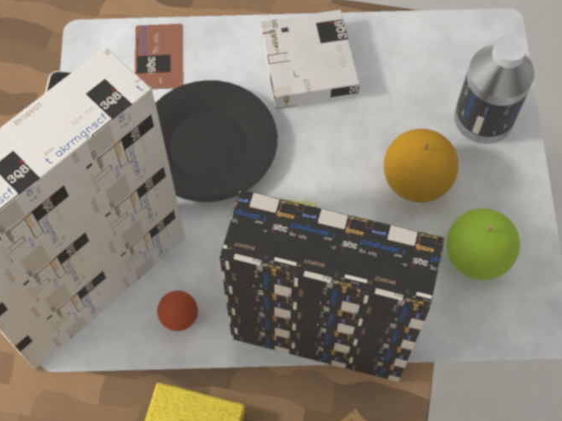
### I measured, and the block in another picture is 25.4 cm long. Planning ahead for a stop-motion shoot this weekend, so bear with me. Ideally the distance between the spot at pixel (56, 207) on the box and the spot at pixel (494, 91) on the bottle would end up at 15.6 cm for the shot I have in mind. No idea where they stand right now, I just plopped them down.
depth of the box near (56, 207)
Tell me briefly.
73.8 cm.

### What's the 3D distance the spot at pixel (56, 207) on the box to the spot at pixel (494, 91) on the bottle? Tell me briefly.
It comes to 44.9 cm.

